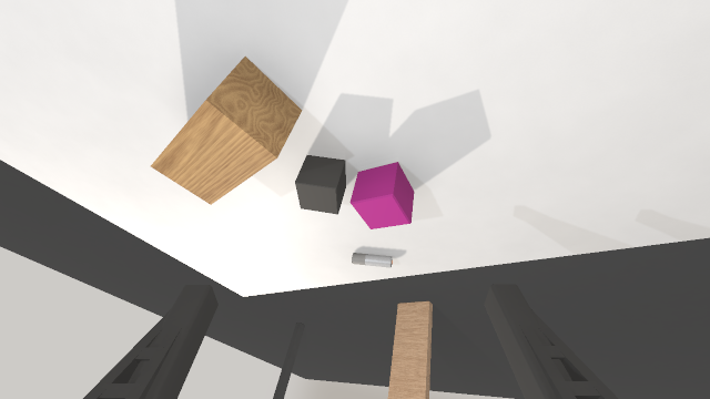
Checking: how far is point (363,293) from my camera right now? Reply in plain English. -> The range from the camera to point (363,293) is 2237 mm.
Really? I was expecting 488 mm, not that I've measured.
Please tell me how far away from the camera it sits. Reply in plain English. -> The distance between the lens and point (363,293) is 2237 mm.
